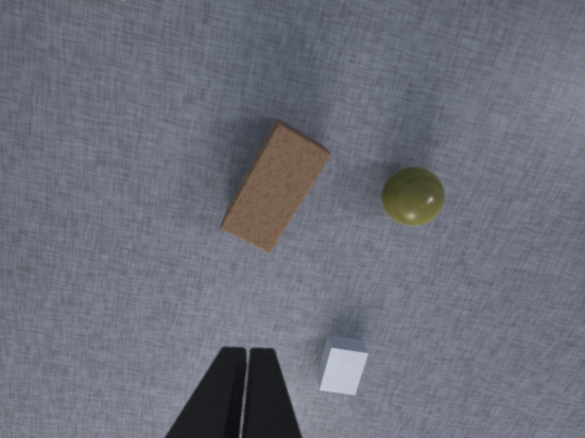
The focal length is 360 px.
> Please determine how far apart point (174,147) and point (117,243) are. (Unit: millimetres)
Approximately 86 mm.
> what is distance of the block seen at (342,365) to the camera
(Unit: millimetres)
Approximately 295 mm.
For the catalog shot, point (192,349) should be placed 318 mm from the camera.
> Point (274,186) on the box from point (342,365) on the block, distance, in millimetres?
Approximately 164 mm.
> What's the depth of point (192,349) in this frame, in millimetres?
Approximately 301 mm.
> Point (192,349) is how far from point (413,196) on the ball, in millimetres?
Approximately 212 mm.
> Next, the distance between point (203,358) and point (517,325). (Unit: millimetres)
Approximately 262 mm.
